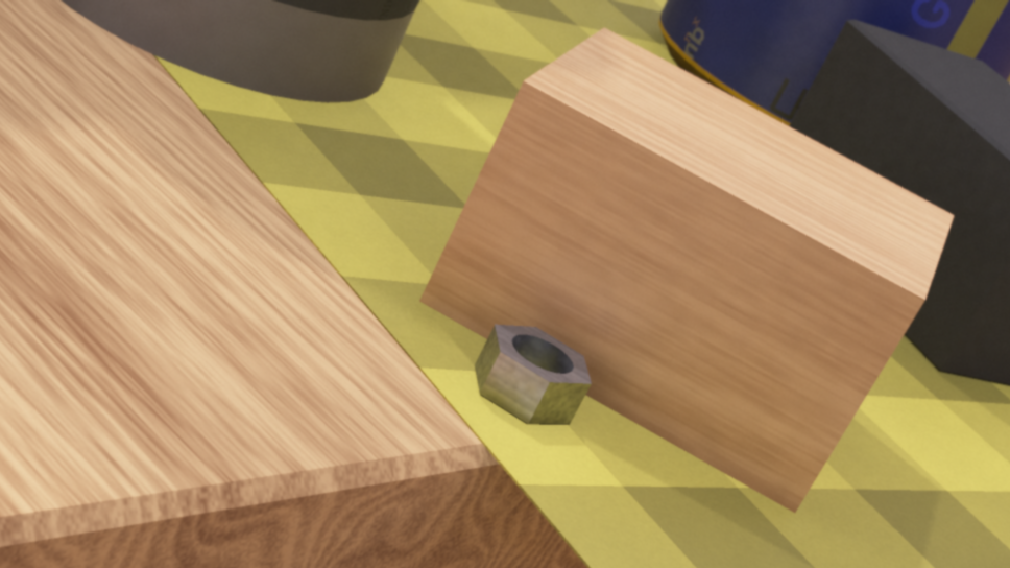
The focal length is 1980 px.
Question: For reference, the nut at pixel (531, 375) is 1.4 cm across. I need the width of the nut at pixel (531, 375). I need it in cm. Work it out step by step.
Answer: True size = 1.4 cm (given)
There's nothing to calculate: the width is 1.4 cm.
